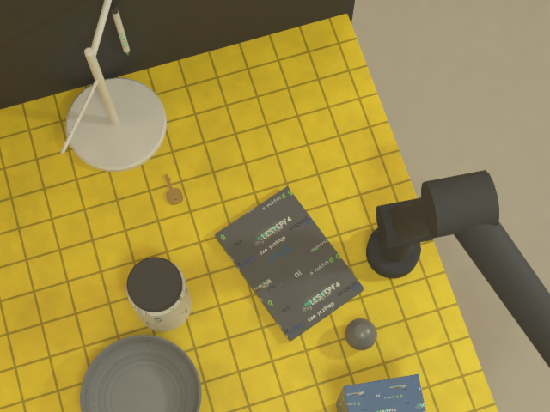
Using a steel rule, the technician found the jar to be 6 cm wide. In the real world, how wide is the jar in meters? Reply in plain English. From what you told me, 0.06 metres.
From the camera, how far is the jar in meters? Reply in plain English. Depth: 1.01 metres.
